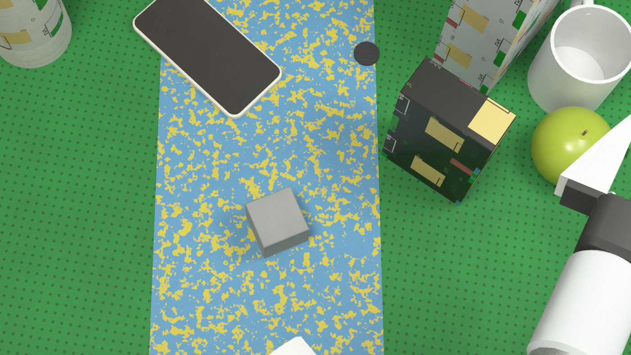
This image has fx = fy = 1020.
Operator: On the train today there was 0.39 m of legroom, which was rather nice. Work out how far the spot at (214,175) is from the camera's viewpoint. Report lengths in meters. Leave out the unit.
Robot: 0.955
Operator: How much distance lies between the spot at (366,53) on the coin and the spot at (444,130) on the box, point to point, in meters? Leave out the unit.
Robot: 0.195
